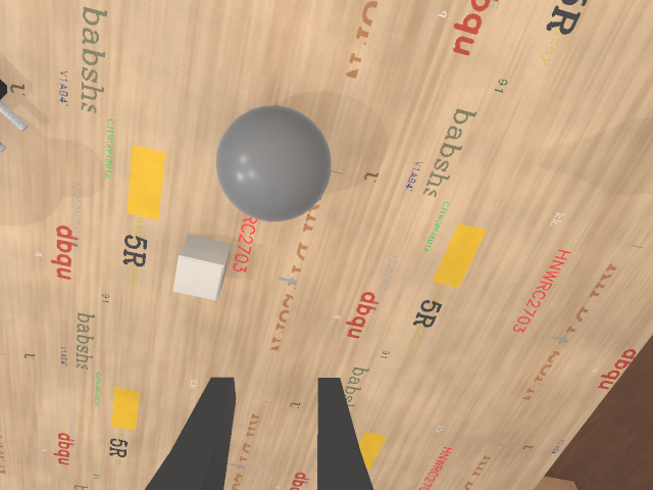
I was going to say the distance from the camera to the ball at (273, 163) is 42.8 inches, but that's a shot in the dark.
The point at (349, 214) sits 11.8 inches from the camera.
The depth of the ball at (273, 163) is 8.8 inches.
